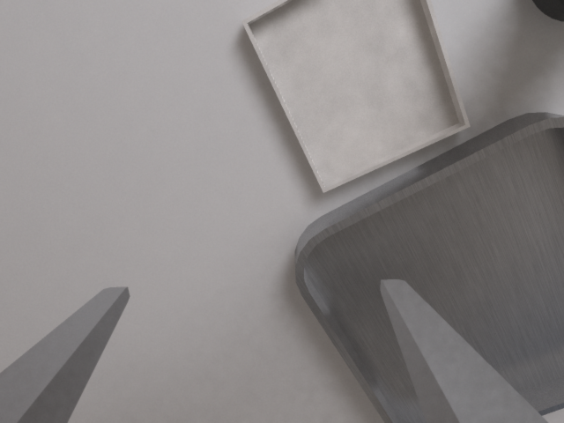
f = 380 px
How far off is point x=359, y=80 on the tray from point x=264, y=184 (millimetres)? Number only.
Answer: 120
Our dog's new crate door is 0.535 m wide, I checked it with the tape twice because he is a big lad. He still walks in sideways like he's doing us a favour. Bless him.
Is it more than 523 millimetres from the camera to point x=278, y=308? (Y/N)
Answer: N
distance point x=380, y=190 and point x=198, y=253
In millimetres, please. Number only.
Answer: 184
